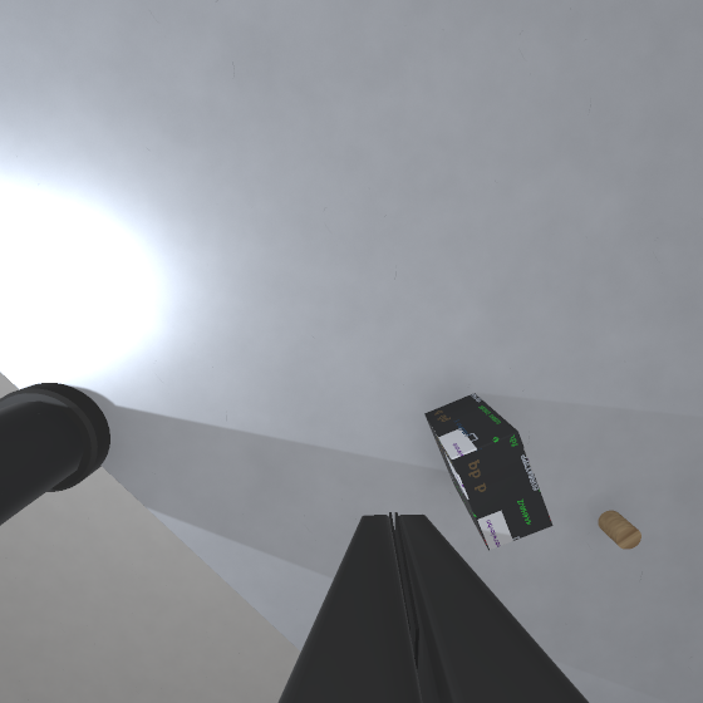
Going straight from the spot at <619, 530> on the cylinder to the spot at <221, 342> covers 374mm.
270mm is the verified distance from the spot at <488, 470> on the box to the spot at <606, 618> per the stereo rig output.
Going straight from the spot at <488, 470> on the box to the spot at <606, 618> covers 270mm.
